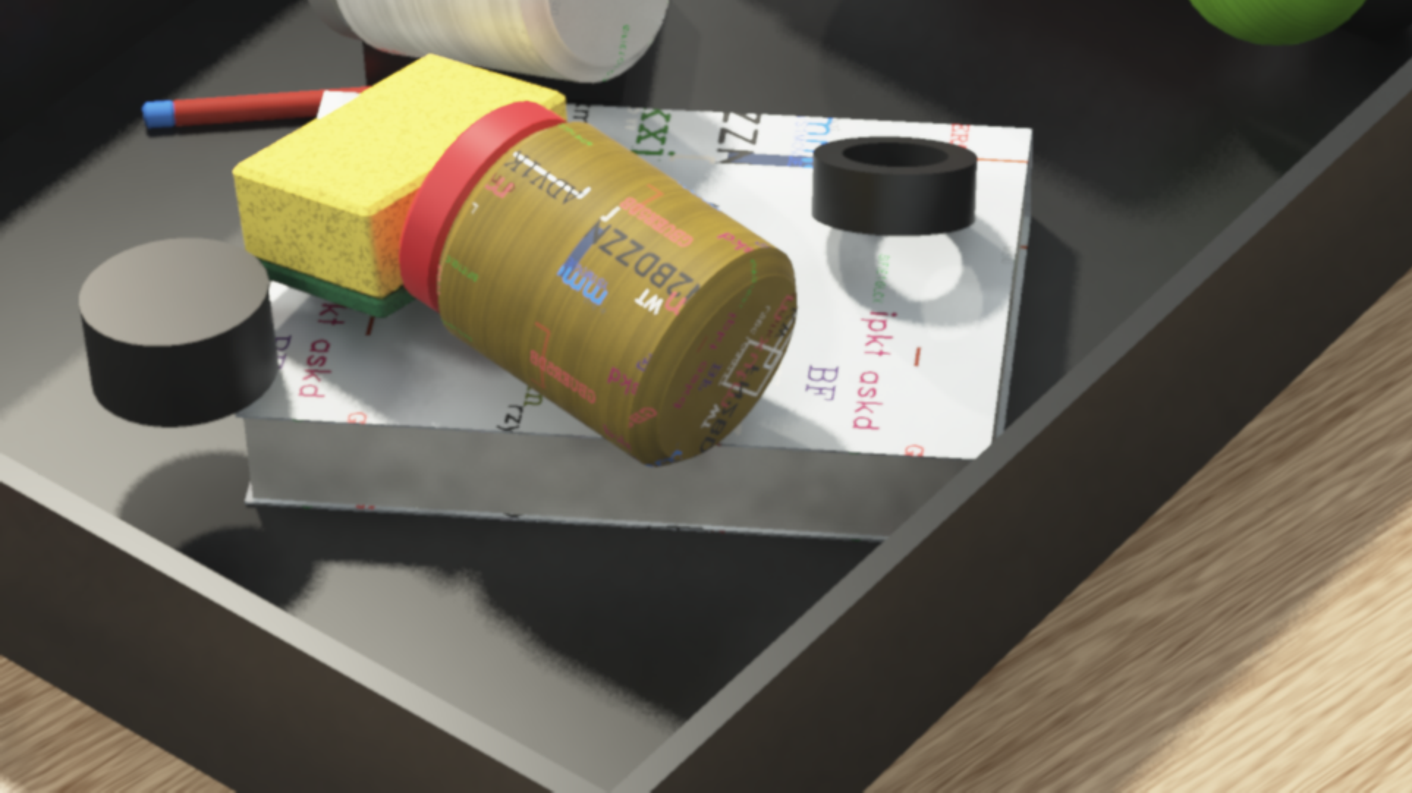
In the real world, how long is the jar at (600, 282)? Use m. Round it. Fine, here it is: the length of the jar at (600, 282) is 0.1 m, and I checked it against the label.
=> 0.1 m
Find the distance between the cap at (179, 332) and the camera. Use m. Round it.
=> about 1.4 m
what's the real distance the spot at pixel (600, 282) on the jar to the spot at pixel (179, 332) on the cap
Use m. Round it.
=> about 0.1 m
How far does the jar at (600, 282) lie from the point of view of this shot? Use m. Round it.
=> about 1.4 m
